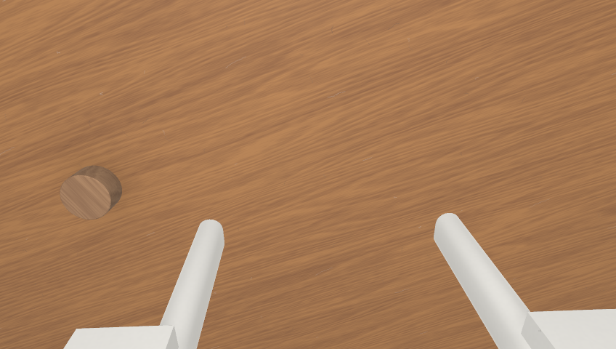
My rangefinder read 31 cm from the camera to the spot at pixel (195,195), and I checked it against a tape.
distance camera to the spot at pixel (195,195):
31 cm.
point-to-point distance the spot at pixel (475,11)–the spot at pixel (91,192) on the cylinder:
30.6 cm.
